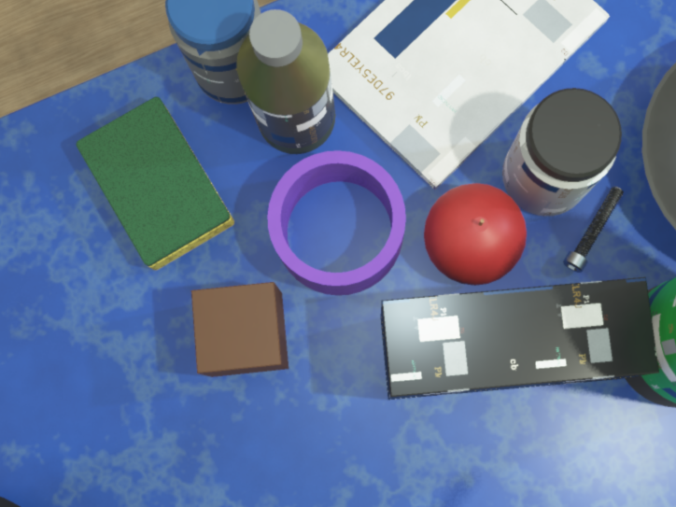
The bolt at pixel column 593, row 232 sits 62.9 cm from the camera.
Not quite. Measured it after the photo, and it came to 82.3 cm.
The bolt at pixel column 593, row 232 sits 82.3 cm from the camera.
